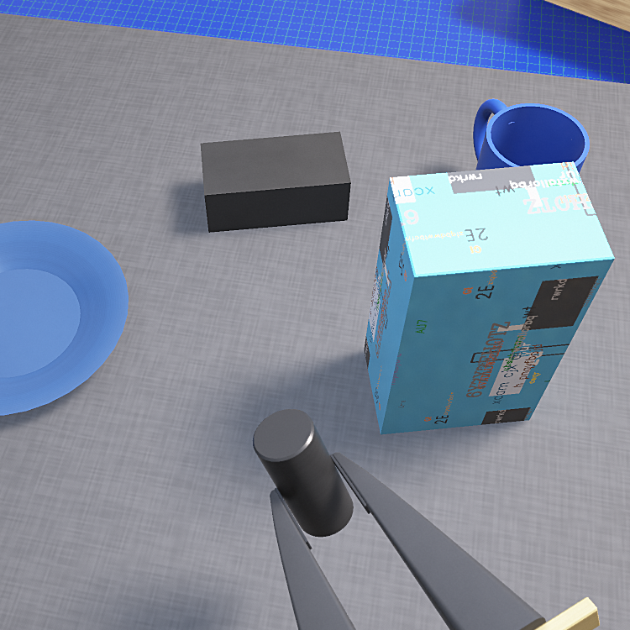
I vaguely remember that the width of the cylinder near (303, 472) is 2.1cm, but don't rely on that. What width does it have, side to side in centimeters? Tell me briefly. The true width of the cylinder near (303, 472) is 2.7cm.
